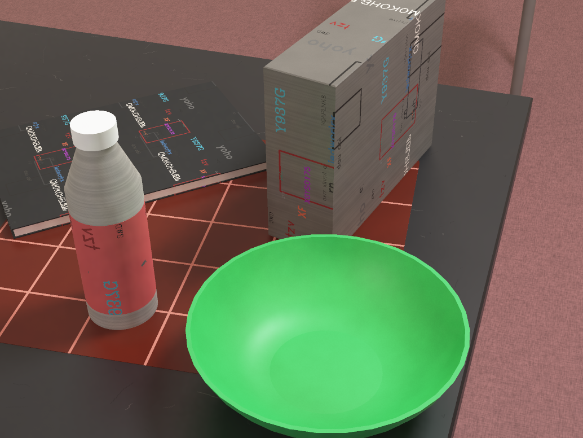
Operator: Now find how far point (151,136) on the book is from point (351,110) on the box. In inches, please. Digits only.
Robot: 10
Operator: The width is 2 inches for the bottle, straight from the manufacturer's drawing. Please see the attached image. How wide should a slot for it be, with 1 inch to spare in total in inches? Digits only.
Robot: 3
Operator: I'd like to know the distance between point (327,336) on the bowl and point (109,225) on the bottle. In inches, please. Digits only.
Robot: 7
